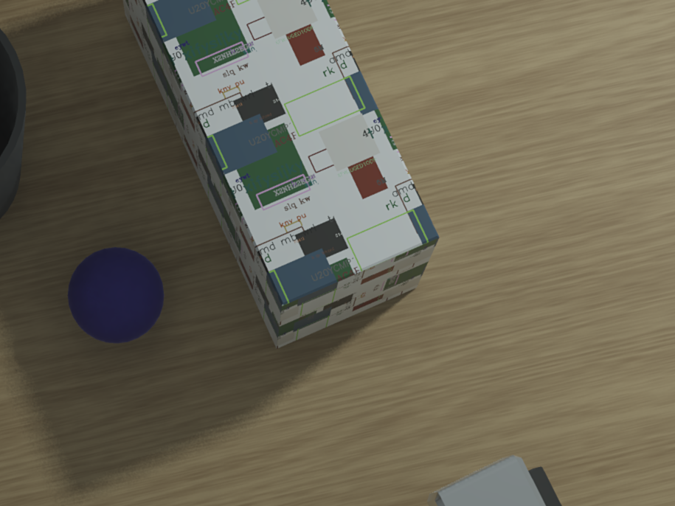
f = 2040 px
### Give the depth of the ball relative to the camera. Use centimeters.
82.6

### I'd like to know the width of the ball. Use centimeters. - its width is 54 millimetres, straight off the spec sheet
5.4

